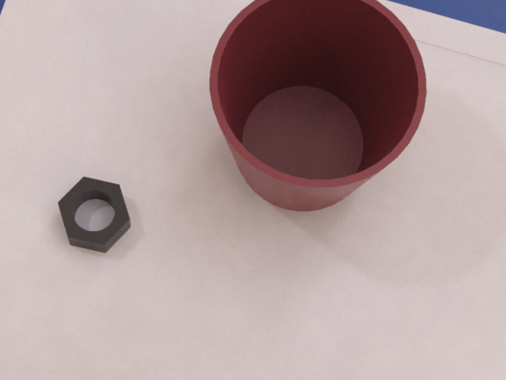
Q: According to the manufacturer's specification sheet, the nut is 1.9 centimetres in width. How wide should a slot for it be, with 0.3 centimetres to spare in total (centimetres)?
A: 2.2 centimetres
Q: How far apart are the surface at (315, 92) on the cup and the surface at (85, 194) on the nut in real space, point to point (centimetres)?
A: 7.9 centimetres
